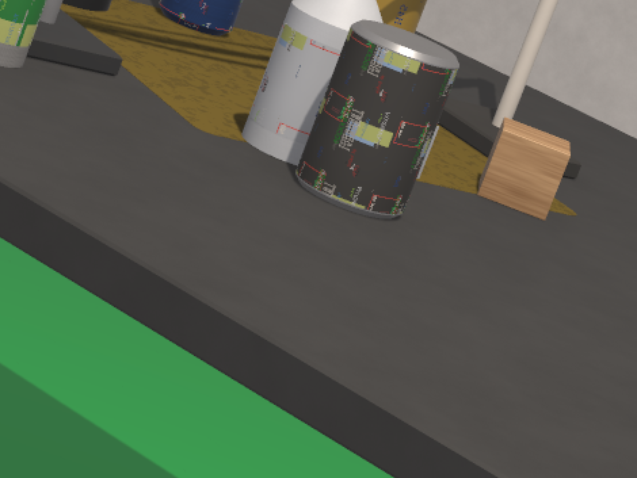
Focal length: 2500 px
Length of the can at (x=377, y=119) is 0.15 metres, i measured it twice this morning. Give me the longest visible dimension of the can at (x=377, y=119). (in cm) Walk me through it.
Real size = 15.0 cm, as given
There's nothing to calculate: the length is 15.0 cm.
